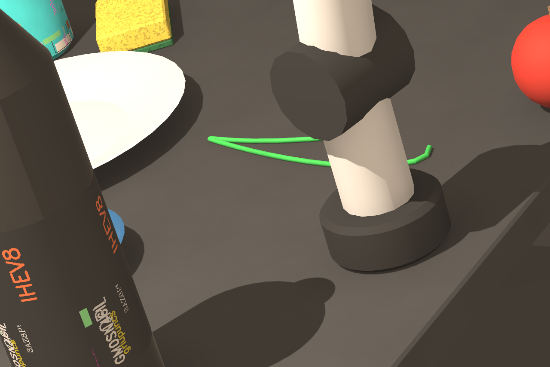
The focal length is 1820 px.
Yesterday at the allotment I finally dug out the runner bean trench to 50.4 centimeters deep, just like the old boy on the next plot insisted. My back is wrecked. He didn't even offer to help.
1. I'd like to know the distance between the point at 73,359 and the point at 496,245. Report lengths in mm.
Around 292 millimeters.
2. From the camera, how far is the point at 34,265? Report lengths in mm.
Around 1049 millimeters.
